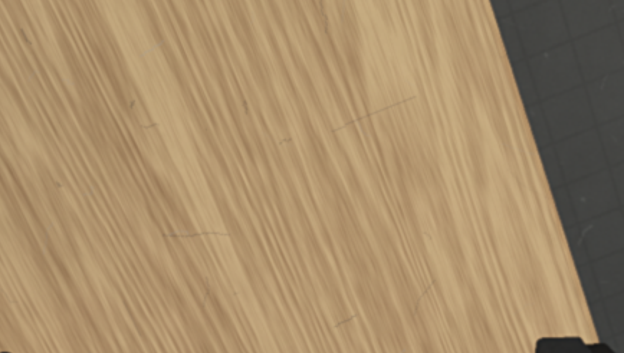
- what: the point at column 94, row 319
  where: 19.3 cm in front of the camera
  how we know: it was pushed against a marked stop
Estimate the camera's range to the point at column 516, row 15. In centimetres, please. 70.1
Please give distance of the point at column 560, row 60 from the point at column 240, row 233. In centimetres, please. 57.2
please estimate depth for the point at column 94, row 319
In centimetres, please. 19.3
